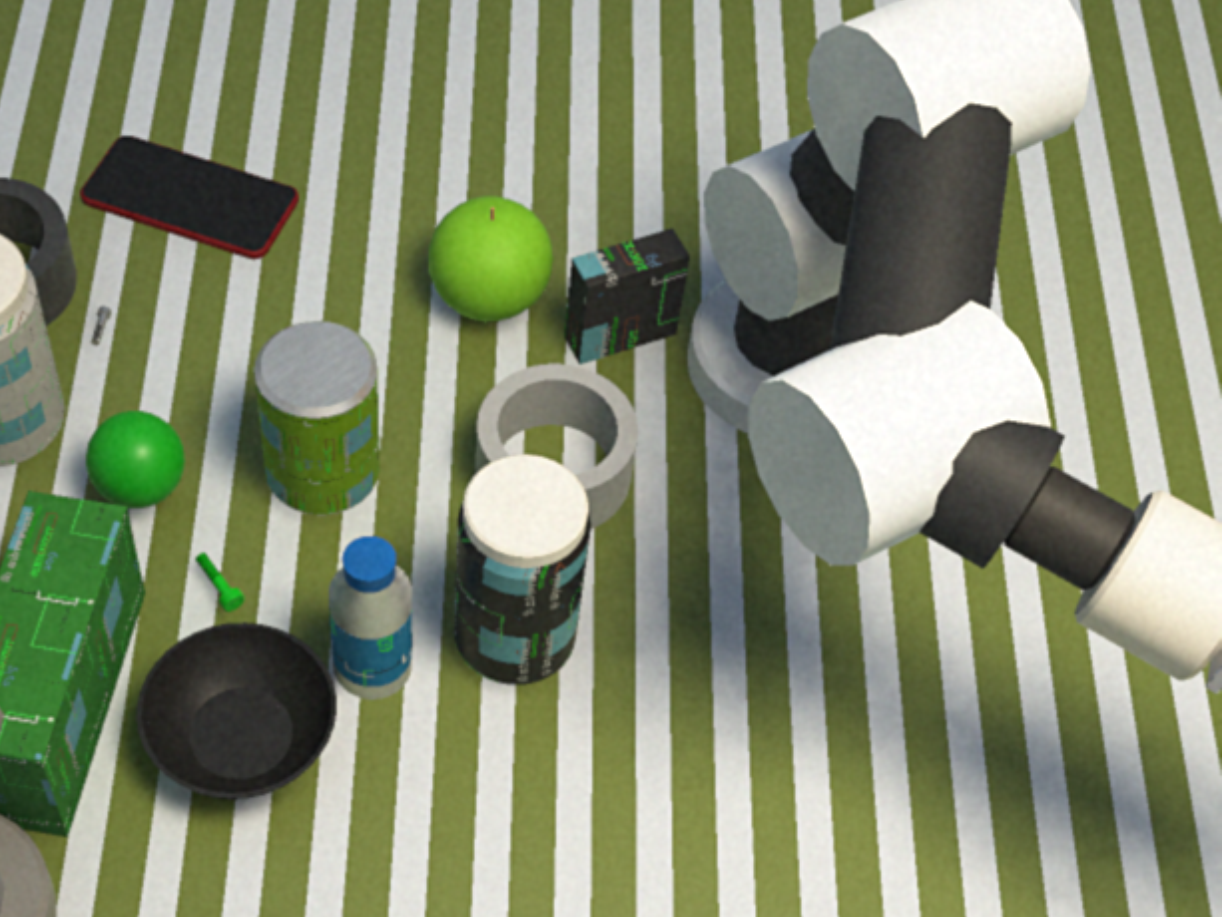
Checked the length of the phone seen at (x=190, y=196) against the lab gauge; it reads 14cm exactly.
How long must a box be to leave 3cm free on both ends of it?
20cm
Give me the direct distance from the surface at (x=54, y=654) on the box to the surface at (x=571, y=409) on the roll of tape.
37.2cm
